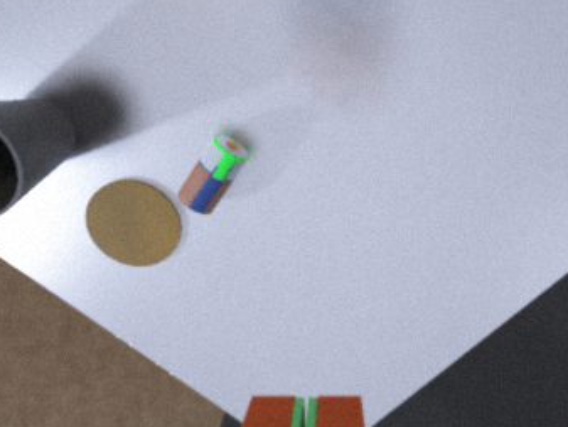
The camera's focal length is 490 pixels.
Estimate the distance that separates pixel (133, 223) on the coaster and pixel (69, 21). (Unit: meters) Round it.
approx. 0.17 meters
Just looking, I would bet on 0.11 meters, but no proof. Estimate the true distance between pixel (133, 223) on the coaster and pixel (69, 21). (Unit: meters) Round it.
approx. 0.17 meters
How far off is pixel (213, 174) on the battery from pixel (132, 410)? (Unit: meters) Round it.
approx. 0.59 meters
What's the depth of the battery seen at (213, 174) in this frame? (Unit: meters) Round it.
approx. 0.41 meters
